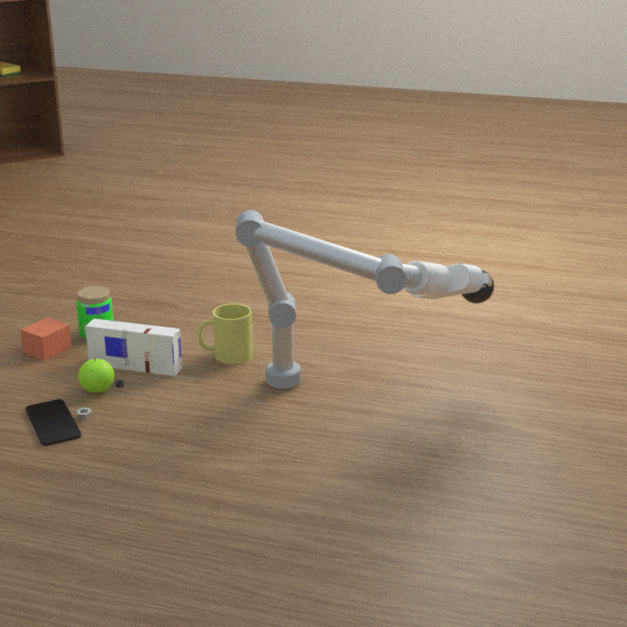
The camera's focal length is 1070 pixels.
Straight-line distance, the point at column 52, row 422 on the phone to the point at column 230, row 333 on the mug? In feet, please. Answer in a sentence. The Euclidean distance from the point at column 52, row 422 on the phone to the point at column 230, row 333 on the mug measures 1.4 feet.
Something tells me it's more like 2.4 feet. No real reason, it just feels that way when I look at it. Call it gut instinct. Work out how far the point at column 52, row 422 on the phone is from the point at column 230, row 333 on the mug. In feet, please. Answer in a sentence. The direct distance between the point at column 52, row 422 on the phone and the point at column 230, row 333 on the mug works out to 1.4 feet.
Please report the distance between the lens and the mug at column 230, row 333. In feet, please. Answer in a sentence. The depth of the mug at column 230, row 333 is 7.3 feet.
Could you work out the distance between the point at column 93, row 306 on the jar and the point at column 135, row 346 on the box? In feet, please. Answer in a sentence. The point at column 93, row 306 on the jar and the point at column 135, row 346 on the box are 0.6 feet apart.
